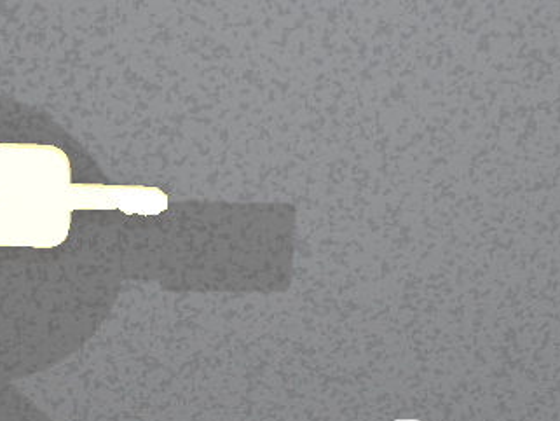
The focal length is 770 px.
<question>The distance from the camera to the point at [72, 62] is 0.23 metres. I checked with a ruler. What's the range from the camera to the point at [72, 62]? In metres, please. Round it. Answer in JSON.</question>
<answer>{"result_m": 0.23}</answer>
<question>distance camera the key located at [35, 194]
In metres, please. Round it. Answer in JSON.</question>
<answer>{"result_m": 0.24}</answer>
